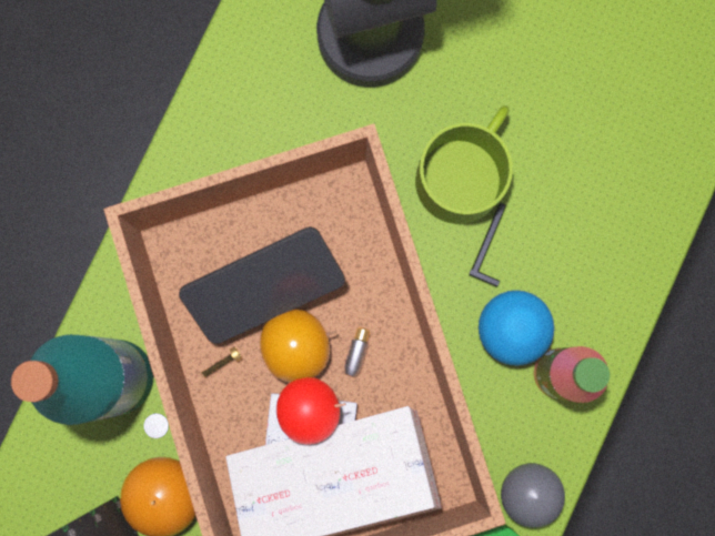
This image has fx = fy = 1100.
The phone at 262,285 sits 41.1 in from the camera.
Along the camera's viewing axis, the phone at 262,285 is 41.1 in out.
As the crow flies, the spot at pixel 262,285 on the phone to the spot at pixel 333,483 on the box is 7.7 in.
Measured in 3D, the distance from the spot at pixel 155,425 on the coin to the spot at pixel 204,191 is 9.9 in.
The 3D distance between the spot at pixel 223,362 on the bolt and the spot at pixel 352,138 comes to 10.4 in.
